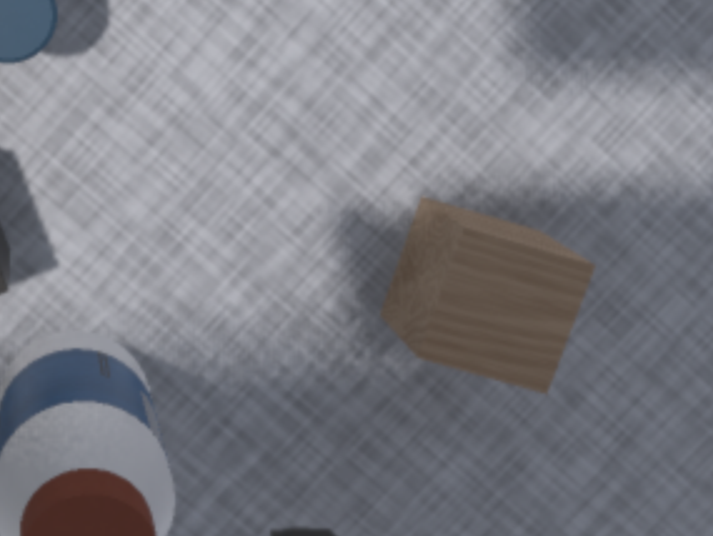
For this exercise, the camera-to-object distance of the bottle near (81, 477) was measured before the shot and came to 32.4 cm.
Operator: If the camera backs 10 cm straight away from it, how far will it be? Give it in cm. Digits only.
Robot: 42.4
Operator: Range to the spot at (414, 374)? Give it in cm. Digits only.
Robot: 44.1
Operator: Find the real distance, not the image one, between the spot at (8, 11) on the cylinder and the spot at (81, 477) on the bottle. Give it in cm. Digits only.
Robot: 12.3
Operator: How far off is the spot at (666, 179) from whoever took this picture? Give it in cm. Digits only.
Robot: 44.4
